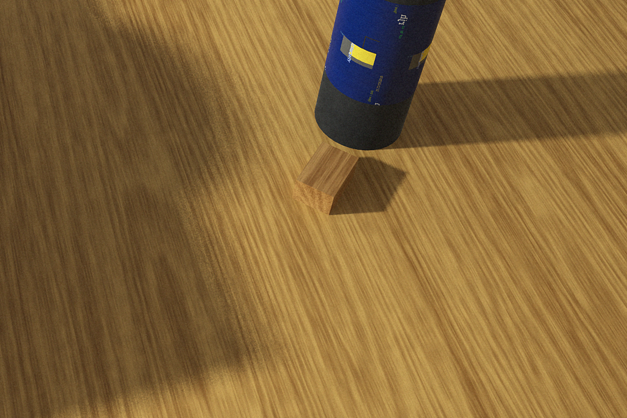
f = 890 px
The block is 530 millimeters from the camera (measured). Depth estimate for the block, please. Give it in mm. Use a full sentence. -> The camera sees the block at a depth of 530 millimeters.
